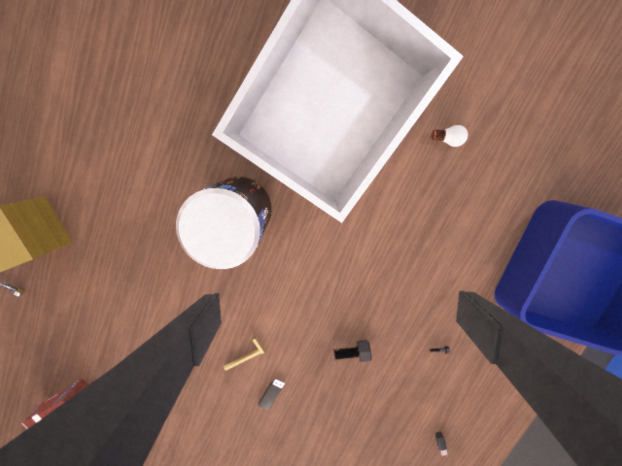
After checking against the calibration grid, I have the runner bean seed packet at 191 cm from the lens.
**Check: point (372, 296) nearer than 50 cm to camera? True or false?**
true

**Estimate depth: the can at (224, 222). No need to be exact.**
around 29 cm

